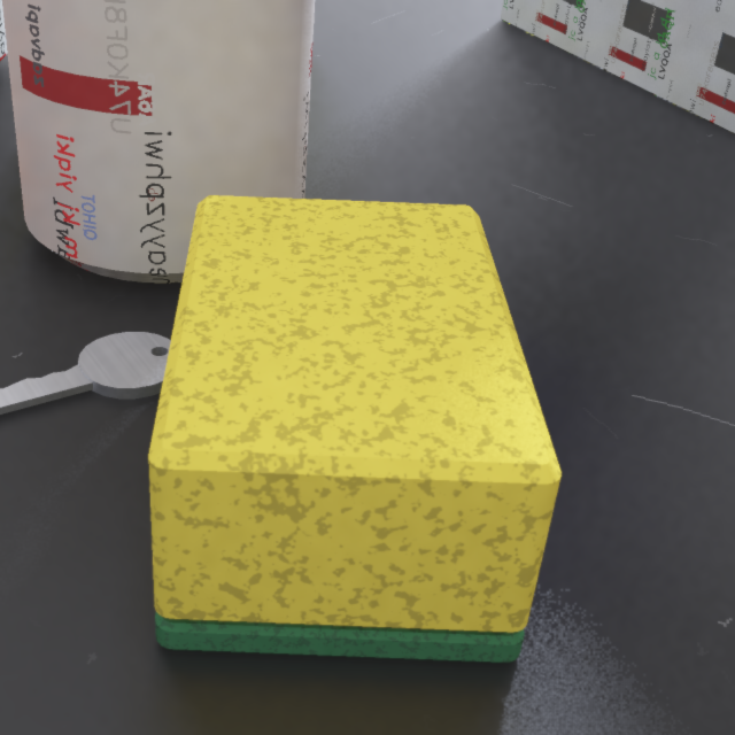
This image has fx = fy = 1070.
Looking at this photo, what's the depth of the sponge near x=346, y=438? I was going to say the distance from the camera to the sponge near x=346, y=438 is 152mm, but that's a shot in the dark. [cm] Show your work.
Actual size ≈ 5.9 cm
Endpoints: (155, 420), (548, 436)
Size in pixels = sqrt((548 - 155)^2 + (436 - 420)^2) = 393 px
Distance from the camera = focal length * actual size / size in pixels = 1070 * 5.9 / 393 = 16.1 cm
